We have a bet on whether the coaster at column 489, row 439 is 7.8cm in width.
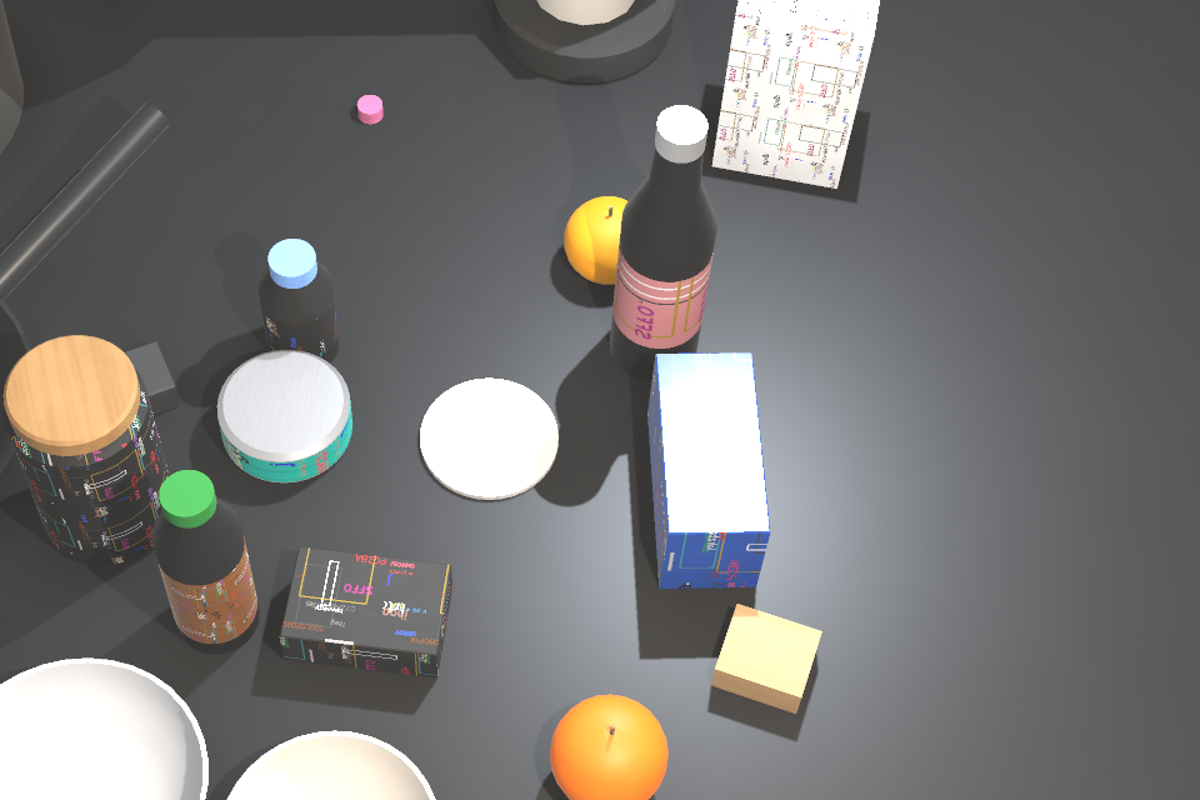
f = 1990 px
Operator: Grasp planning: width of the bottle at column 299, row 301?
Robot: 4.6cm
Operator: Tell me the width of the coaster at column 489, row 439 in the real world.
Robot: 9cm
